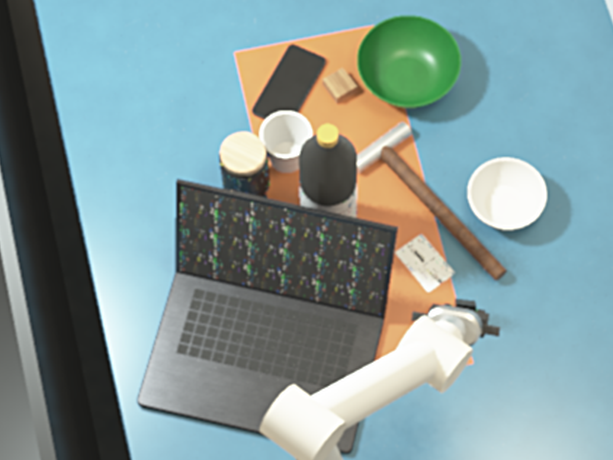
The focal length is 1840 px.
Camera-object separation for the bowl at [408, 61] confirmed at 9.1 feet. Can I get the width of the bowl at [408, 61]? For the bowl at [408, 61], the width is 0.5 feet.
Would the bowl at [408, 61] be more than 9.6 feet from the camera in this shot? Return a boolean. False
